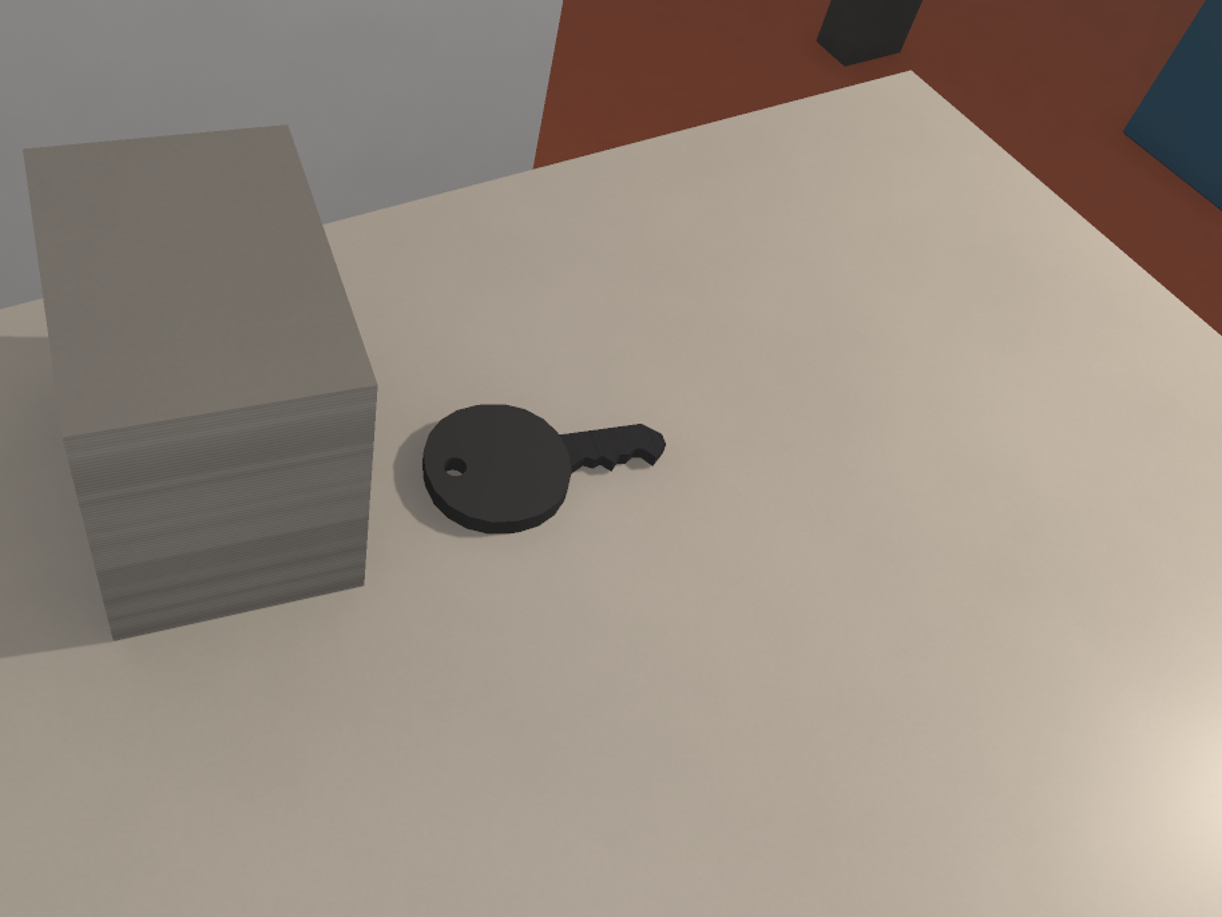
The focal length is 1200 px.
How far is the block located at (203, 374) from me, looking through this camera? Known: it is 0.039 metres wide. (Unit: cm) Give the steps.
Physical size = 3.9 cm (as stated)
Edges: (56, 397), (359, 331)
Apparent size = sqrt((359 - 56)**2 + (397 - 331)**2) = 310 px
Distance from the camera = focal length * physical size / apparent size = 1200 * 3.9 / 310 = 15.1 cm
